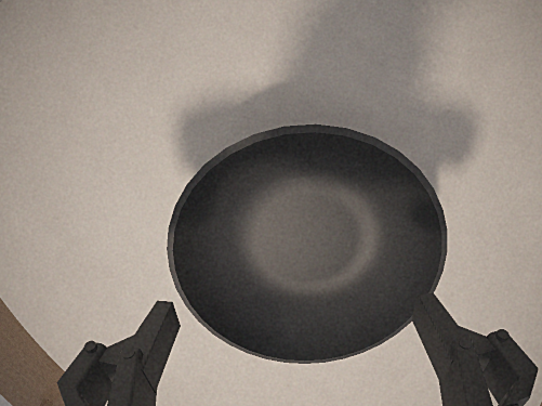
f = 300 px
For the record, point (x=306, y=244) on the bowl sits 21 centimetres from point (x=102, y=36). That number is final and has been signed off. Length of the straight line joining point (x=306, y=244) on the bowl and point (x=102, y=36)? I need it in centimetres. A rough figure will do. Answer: 21
